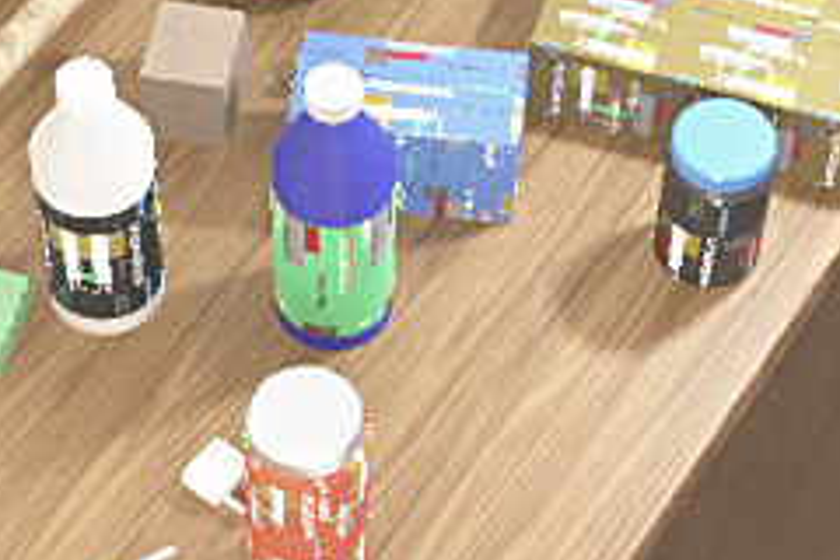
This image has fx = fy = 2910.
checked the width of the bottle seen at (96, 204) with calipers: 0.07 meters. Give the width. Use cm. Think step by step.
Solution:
Real size = 7.0 cm (given)
Answer: 7.0 cm
